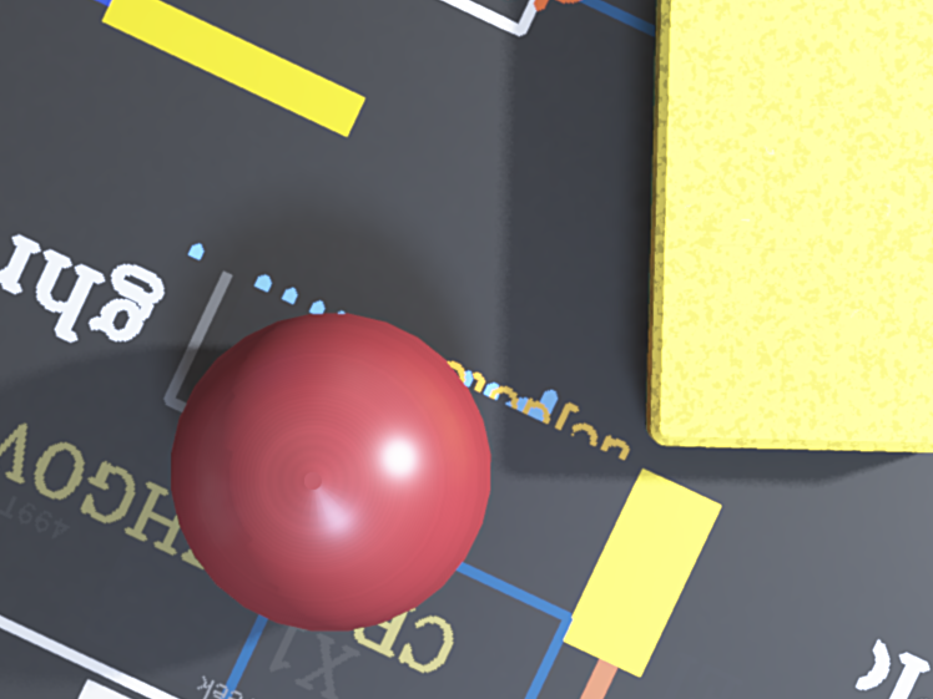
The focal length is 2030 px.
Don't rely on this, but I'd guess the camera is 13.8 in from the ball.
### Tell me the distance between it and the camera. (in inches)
15.5 in

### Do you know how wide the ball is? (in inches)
2.5 in

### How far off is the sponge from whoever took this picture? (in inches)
16.8 in

